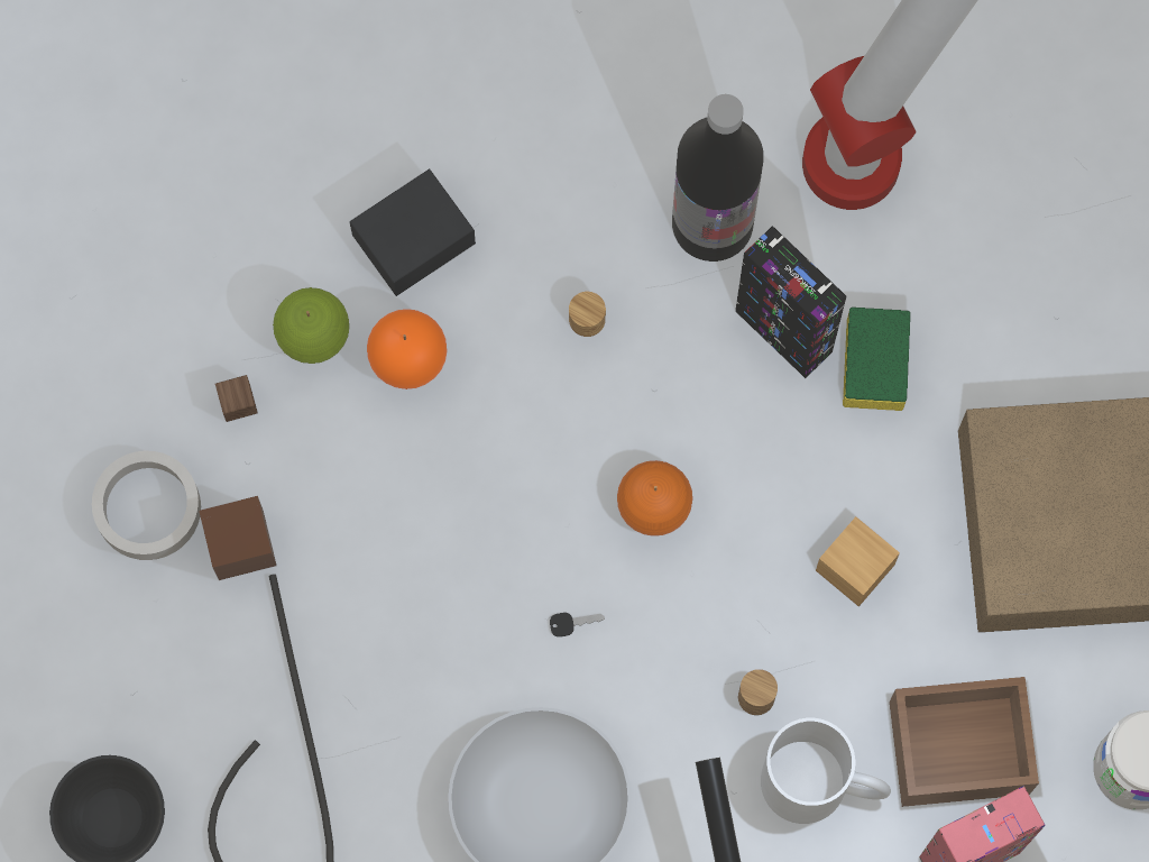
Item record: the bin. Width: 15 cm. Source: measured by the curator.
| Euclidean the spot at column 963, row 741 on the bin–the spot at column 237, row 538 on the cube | 84 cm |
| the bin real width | 15 cm |
